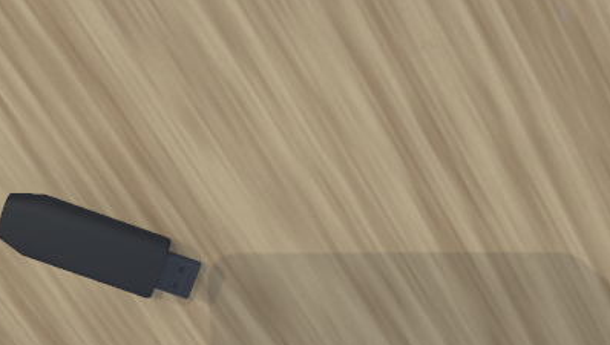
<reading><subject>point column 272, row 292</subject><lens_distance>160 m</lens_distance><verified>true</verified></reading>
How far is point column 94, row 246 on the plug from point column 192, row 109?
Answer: Around 32mm.
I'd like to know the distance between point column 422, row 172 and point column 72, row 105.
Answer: Around 67mm.
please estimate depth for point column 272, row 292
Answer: Roughly 162mm. The 160 m figure must have the wrong number or unit.
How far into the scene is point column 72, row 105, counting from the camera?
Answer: Around 148mm.
